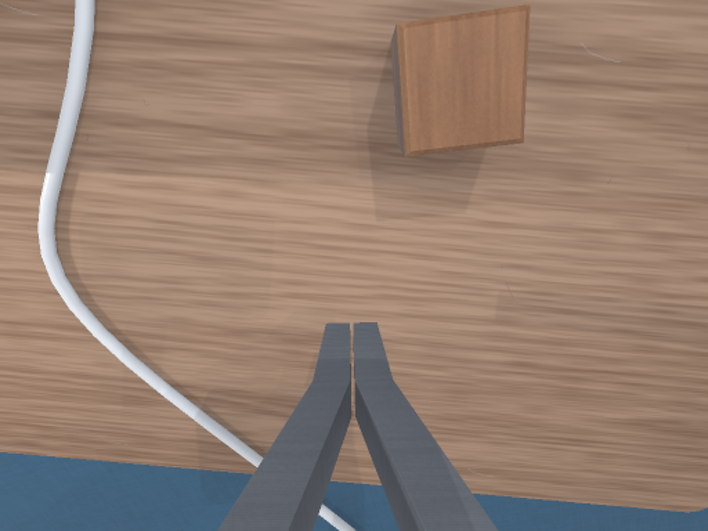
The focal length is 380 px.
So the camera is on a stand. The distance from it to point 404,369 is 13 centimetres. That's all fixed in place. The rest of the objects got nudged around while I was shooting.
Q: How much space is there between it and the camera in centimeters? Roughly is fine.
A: 13
